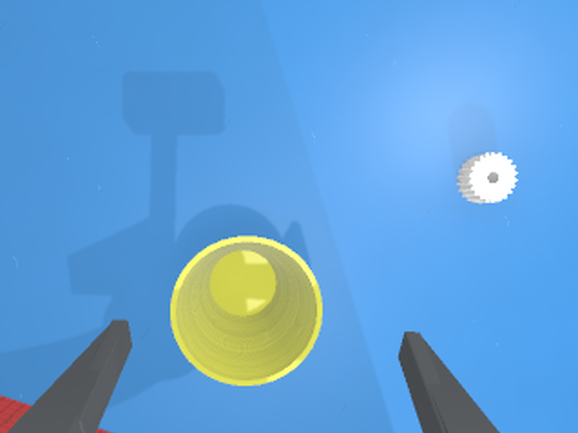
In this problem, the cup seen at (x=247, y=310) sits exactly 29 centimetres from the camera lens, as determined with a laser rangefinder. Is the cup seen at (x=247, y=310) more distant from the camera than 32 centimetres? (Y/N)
N

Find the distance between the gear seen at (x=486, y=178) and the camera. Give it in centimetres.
Depth: 30 centimetres.

